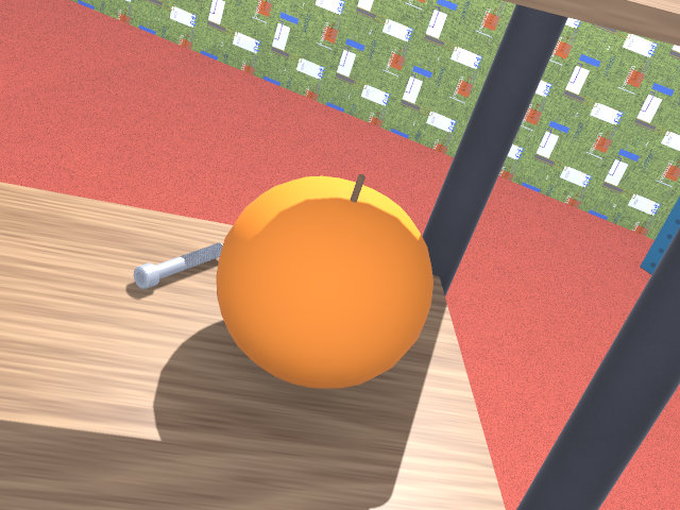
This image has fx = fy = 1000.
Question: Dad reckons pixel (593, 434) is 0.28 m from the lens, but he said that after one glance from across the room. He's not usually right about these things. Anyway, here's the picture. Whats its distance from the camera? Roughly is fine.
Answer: Depth: 0.29 m.

